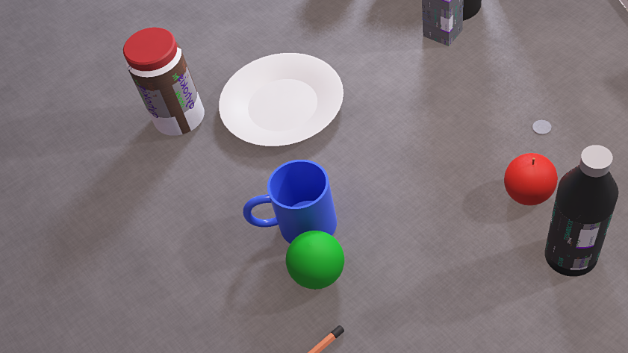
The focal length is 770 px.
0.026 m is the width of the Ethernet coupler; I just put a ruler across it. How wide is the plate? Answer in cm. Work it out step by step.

Distance from the camera ≈ 105.6 cm
Opposite edges: (220, 114), (341, 84)
Size in pixels = √((341 − 220)² + (114 − 84)²) = 125 px
Actual size = distance from the camera × size in pixels / focal length = 105.6 × 125 / 770 = 17.1 cm
